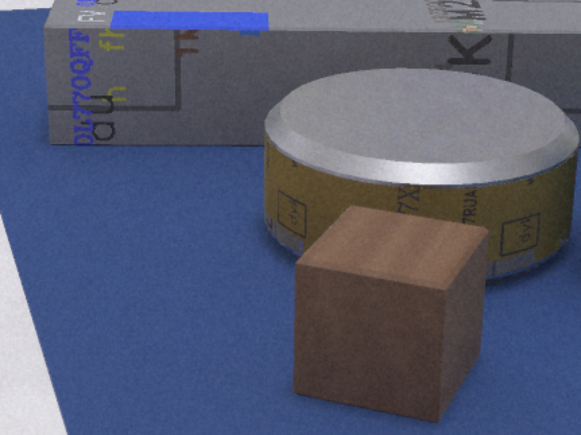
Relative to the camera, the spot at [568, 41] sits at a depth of 48 cm.
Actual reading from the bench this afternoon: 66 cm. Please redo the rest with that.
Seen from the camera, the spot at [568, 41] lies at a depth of 66 cm.
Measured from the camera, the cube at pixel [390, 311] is 45 cm away.
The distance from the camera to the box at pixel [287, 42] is 66 cm.
